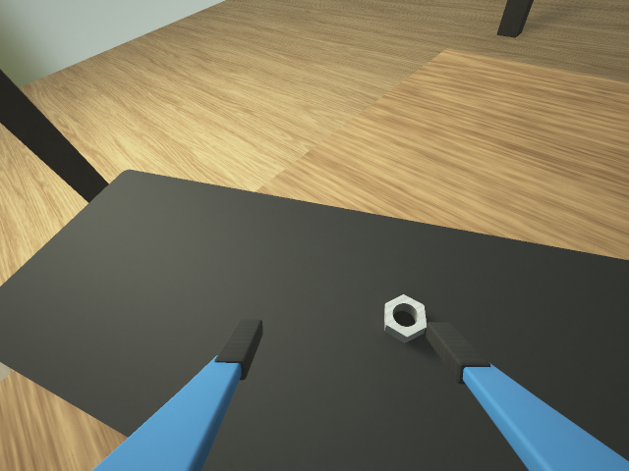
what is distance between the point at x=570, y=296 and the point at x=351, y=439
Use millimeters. About 175 mm
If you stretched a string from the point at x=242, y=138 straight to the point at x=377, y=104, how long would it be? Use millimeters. About 1676 mm
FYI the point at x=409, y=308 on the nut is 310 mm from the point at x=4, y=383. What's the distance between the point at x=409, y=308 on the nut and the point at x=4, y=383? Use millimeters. 310 mm
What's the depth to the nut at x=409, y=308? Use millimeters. About 204 mm
